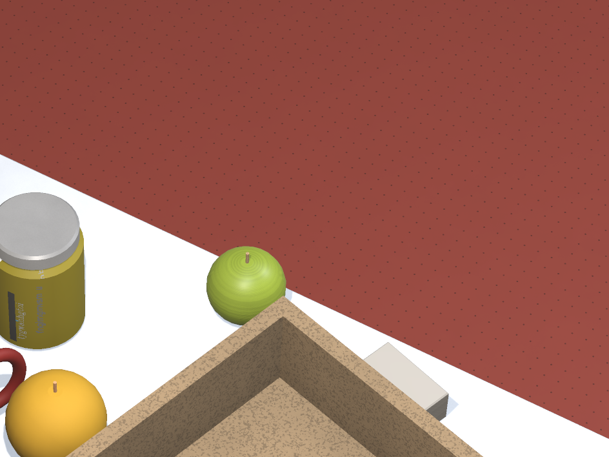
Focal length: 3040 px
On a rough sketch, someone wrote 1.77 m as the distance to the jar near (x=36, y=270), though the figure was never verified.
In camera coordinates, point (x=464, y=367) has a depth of 3.04 m.
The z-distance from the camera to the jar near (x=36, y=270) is 2.2 m.
